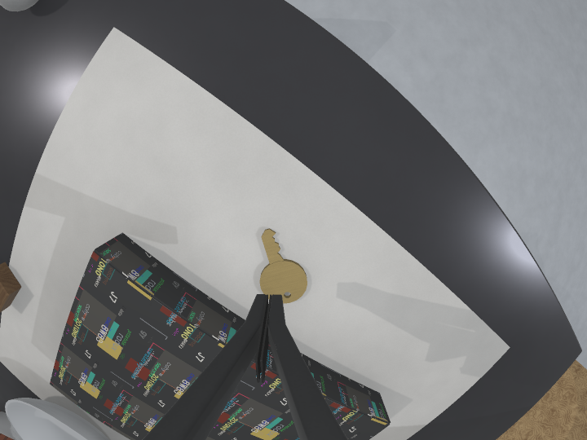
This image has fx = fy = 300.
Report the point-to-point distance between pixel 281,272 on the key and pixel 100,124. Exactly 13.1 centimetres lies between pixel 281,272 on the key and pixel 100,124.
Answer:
13.1 centimetres
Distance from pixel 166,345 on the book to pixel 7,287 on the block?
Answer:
14.6 centimetres
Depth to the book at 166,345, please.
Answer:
13.5 centimetres
